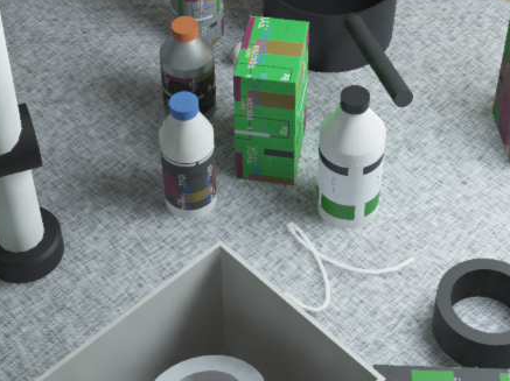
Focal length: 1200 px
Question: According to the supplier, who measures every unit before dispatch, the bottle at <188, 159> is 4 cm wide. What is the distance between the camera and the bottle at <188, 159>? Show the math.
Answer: Real size: about 4.0 cm (as stated)
Endpoints: (161, 157), (214, 153)
Apparent size = sqrt((214 - 161)^2 + (157 - 153)^2) = 53 px
Distance from the camera = focal length * real size / apparent size = 1200 * 4.0 / 53 = 90.6 cm
